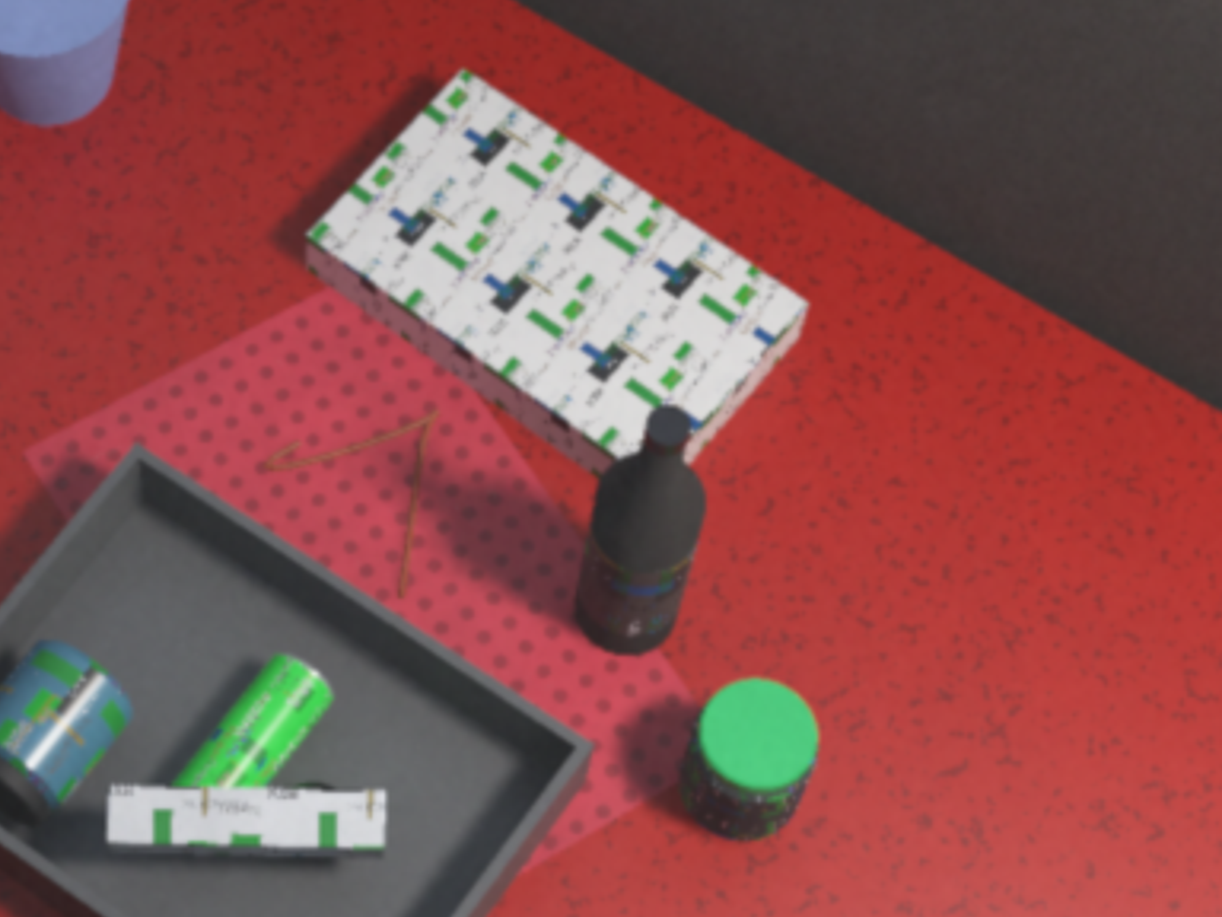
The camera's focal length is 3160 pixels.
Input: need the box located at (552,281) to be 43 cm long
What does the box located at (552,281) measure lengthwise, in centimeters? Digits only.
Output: 33
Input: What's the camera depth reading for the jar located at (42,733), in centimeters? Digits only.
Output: 220
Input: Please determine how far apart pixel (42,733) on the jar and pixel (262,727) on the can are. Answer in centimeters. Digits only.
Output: 16
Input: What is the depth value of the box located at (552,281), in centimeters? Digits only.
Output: 237
